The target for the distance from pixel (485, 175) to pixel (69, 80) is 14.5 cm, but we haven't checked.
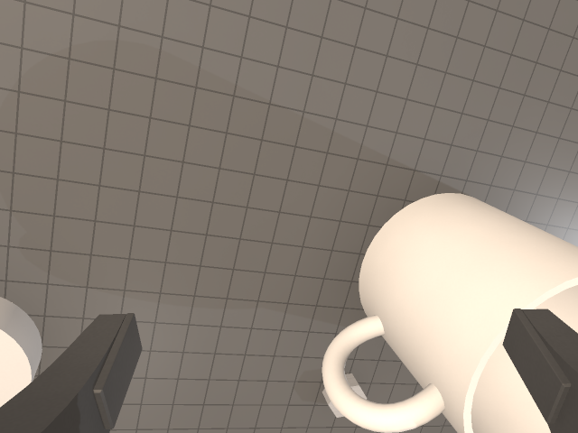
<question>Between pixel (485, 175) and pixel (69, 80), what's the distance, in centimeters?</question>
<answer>approx 19.2 cm</answer>
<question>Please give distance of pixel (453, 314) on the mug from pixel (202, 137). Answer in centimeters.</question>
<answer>Just about 11.8 cm.</answer>
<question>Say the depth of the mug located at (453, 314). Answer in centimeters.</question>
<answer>Roughly 16.5 cm from the viewpoint.</answer>
